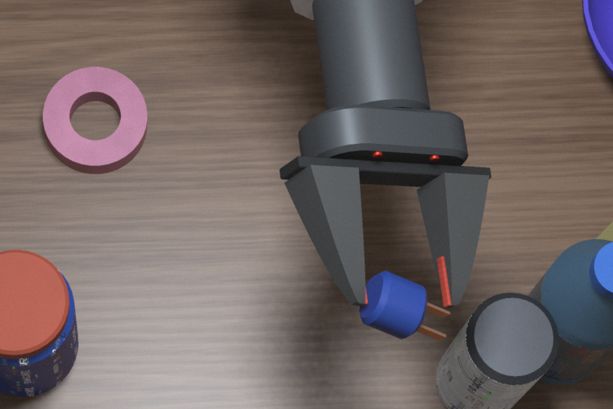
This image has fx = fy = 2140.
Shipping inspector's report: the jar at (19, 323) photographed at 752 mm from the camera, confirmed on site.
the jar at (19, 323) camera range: 752 mm.
